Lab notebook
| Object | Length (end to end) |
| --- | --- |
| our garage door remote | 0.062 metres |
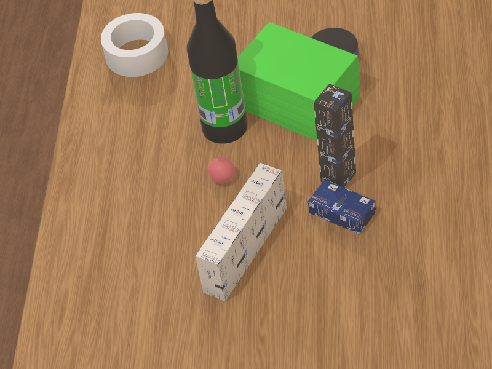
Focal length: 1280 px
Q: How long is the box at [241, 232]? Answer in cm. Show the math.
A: Depth ≈ 191.1 cm
Edge pixels: (203, 289), (282, 171)
Size in pixels = √((282 − 203)² + (289 − 171)²) = 142 px
True size = depth × size in pixels ÷ focal length = 191.1 × 142 ÷ 1280 = 21.2 cm
